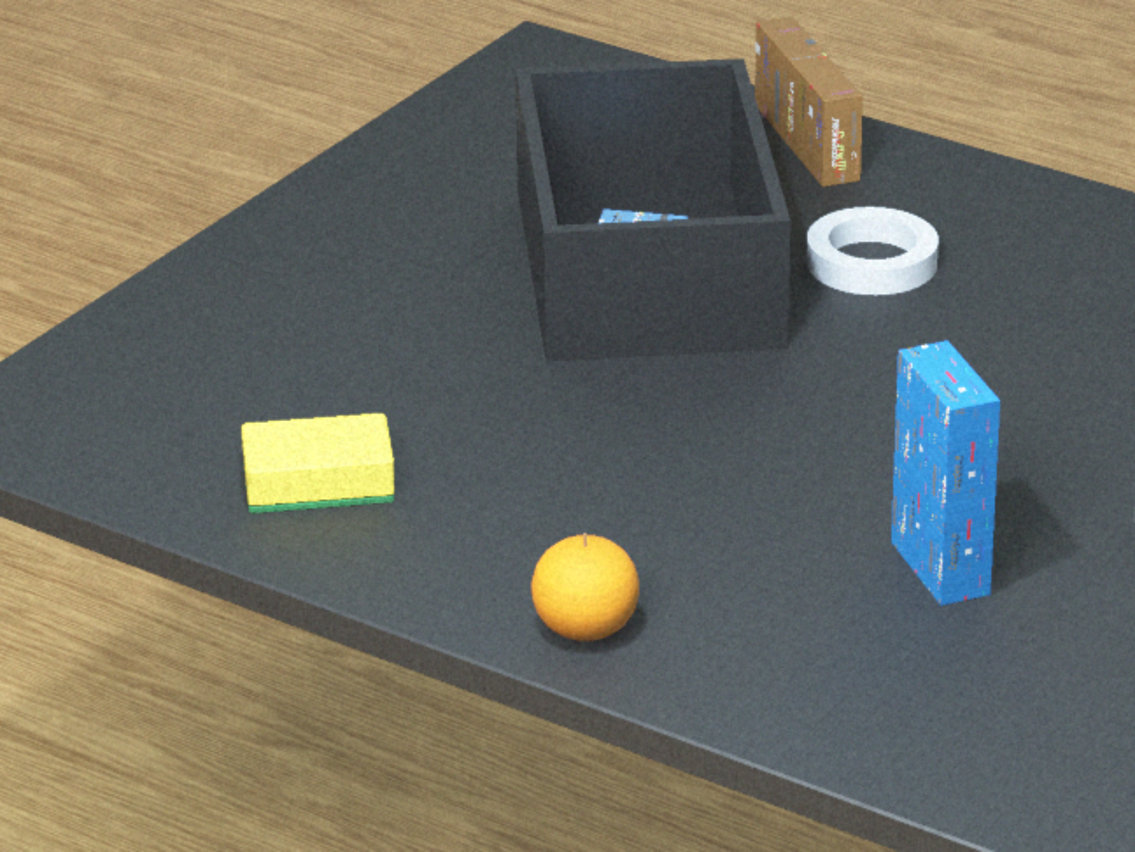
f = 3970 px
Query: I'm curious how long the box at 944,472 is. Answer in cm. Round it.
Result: 19 centimetres
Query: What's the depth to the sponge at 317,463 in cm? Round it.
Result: 304 centimetres
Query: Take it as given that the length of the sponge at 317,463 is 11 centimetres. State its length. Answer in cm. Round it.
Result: 11 centimetres
